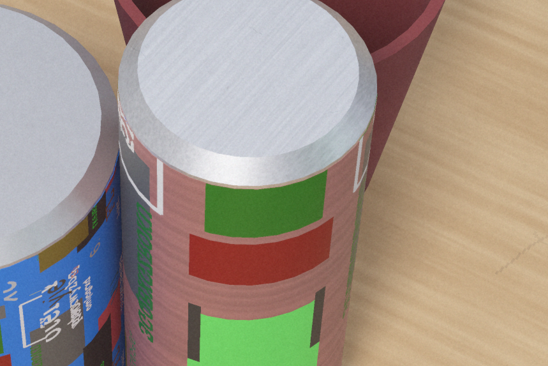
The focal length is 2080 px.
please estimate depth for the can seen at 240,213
roughly 16.4 inches
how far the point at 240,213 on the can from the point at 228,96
roughly 0.9 inches
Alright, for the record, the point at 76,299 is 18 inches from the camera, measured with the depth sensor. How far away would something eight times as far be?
144 inches
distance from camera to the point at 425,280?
roughly 22 inches
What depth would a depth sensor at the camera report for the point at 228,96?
roughly 16.6 inches
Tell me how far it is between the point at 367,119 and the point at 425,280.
roughly 5.6 inches
